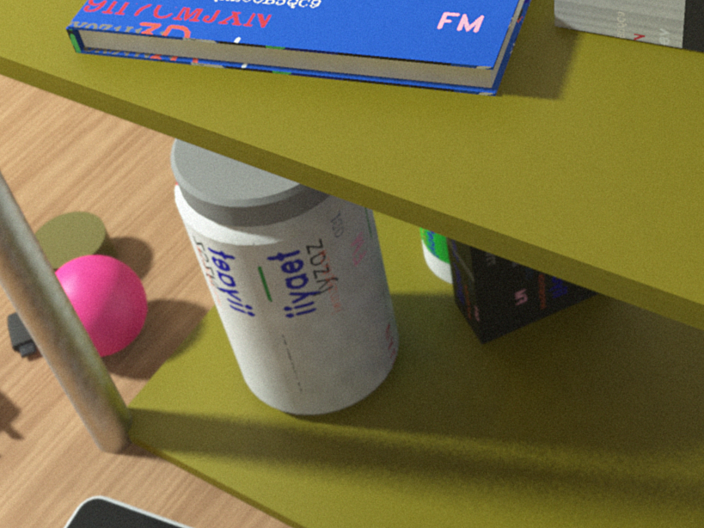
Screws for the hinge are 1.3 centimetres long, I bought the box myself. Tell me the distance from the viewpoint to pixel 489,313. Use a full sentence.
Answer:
The camera sees pixel 489,313 at a depth of 51.8 centimetres.
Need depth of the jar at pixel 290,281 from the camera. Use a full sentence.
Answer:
In camera coordinates, the jar at pixel 290,281 has a depth of 44.7 centimetres.
